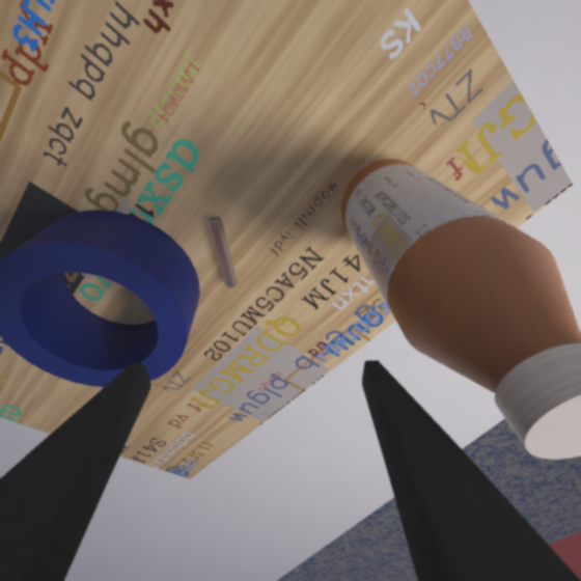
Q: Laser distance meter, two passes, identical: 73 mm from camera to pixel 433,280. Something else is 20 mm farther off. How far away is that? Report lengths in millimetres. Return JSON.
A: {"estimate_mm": 93}
